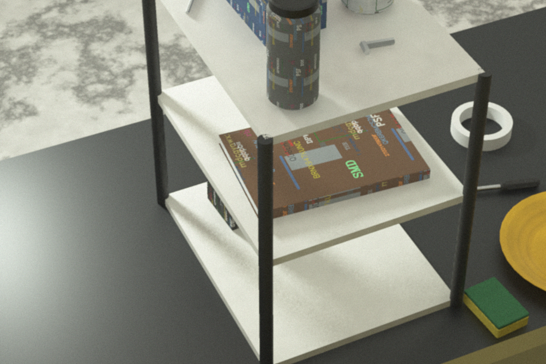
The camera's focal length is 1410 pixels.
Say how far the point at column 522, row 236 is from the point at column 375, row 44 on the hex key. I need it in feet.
1.6

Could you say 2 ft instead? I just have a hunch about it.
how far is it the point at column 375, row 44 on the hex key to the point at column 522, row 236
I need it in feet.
1.6

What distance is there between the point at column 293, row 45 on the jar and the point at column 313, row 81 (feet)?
0.2

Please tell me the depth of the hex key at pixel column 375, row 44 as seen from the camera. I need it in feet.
5.9

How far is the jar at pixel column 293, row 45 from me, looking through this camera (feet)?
5.4

